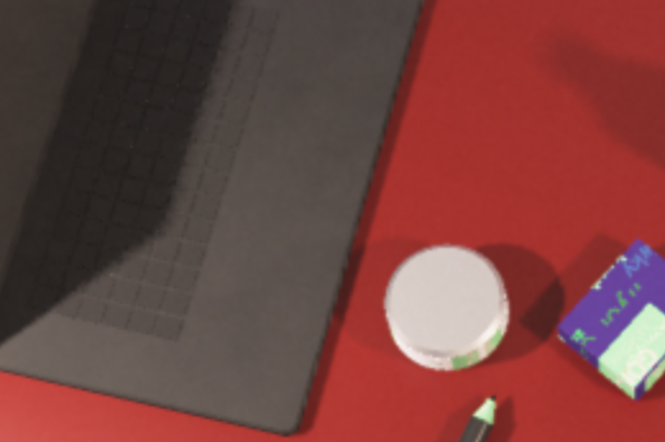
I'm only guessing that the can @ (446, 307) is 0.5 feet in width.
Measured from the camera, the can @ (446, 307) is 5.8 feet away.
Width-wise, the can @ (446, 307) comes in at 0.3 feet.
